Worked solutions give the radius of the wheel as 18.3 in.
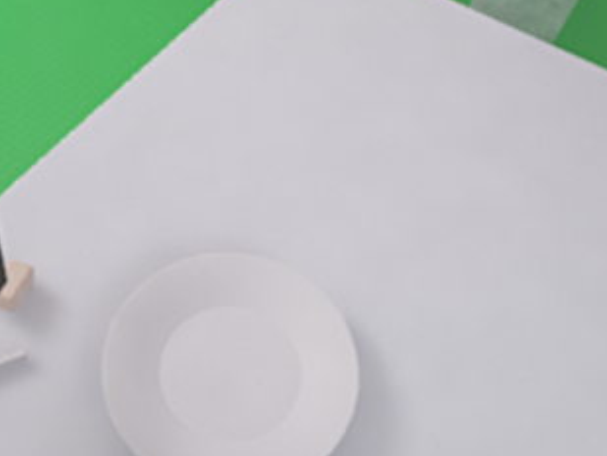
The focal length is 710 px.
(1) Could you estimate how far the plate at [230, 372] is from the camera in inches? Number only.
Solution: 22
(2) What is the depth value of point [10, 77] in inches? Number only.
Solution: 59.9
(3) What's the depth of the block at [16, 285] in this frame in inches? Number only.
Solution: 21.5
